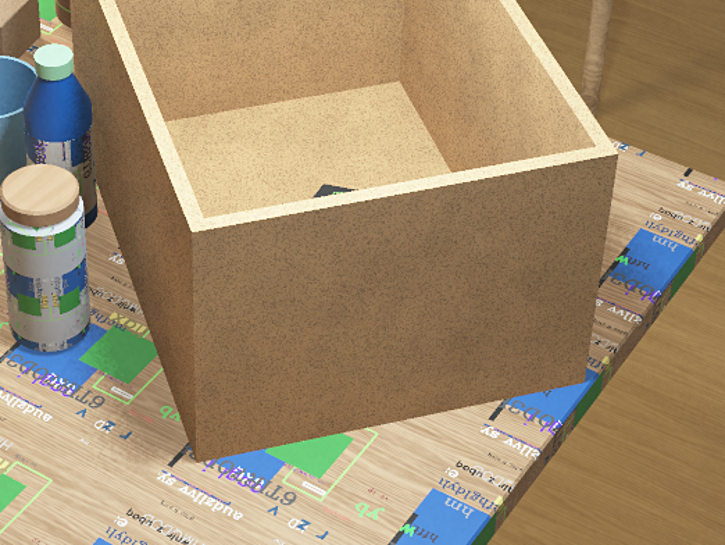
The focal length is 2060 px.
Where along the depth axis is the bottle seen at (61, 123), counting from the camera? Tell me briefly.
About 5.2ft from the camera.
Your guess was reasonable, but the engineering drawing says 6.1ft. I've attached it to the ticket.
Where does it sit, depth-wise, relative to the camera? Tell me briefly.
Depth: 6.1ft.
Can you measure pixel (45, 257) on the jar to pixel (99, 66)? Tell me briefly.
0.7ft
